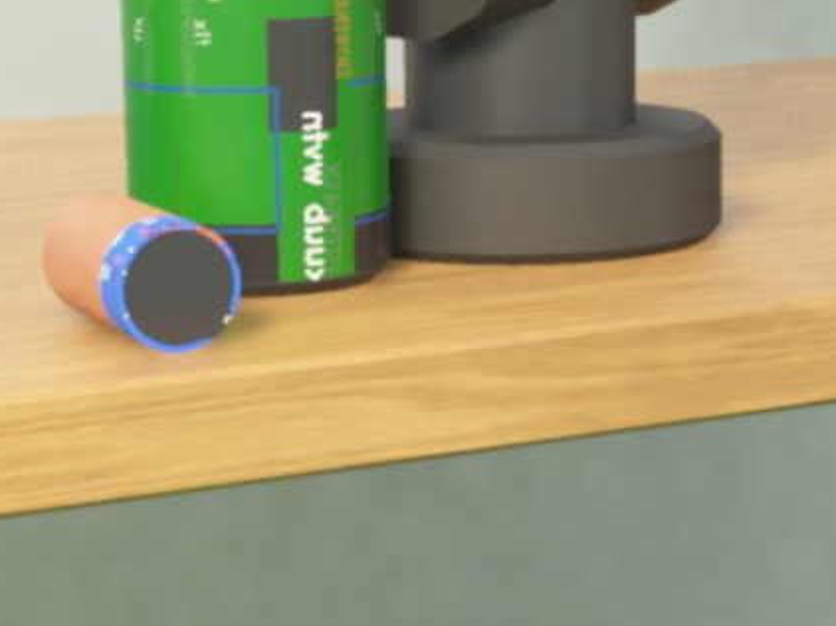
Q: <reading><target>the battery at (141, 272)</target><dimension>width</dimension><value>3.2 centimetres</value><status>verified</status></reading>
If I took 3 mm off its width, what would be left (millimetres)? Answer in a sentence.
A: Going by the figure you gave, it's 29 mm.
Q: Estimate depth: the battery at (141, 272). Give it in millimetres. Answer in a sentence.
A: The camera sees the battery at (141, 272) at a depth of 807 mm.
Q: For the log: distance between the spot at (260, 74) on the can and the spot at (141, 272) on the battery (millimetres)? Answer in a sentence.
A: Taking depth into account, the spot at (260, 74) on the can and the spot at (141, 272) on the battery are 92 mm apart.
